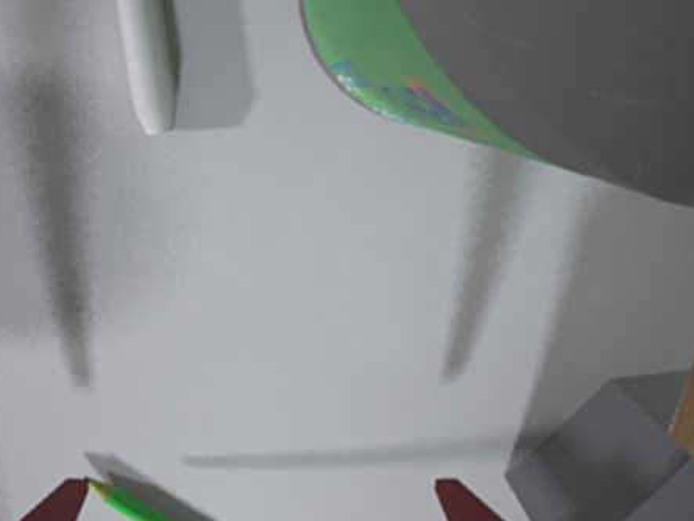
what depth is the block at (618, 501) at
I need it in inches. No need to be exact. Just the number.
6
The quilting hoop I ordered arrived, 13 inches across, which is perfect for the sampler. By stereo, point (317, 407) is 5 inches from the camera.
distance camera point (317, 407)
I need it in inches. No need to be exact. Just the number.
5
